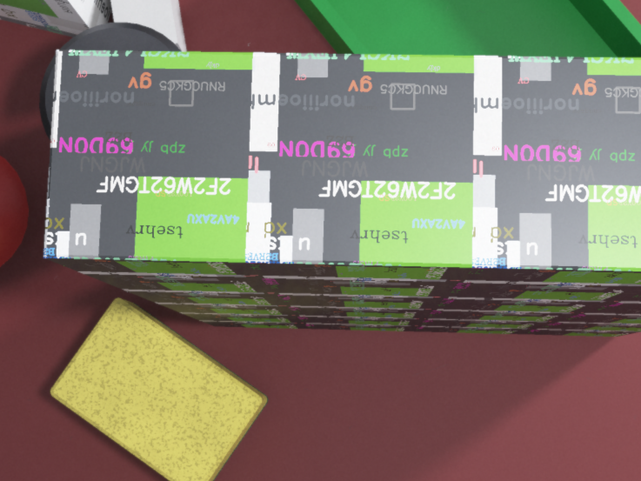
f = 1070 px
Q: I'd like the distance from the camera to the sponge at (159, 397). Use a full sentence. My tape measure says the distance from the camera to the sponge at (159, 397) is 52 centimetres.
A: The camera depth at the sponge at (159, 397) is 52 centimetres.
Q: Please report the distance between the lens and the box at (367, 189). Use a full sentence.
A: The camera is separated from the box at (367, 189) by 25.9 centimetres.
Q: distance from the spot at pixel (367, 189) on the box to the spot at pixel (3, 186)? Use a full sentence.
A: The straight-line distance between the spot at pixel (367, 189) on the box and the spot at pixel (3, 186) is 31.3 centimetres.
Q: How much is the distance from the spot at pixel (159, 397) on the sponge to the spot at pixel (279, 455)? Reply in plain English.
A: Straight-line distance, the spot at pixel (159, 397) on the sponge to the spot at pixel (279, 455): 7.3 centimetres.
